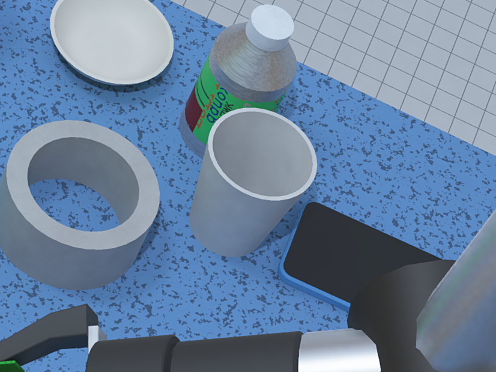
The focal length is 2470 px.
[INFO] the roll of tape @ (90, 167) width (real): 0.1 meters.
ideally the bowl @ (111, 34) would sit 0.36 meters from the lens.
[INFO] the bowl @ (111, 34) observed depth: 1.77 meters.
